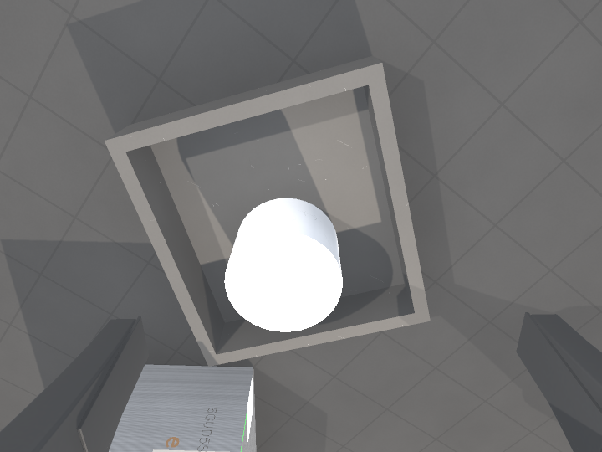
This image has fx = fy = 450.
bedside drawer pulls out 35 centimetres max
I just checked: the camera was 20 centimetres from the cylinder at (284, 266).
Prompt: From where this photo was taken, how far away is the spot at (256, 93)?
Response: approx. 19 centimetres

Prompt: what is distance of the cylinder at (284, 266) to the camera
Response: 20 centimetres

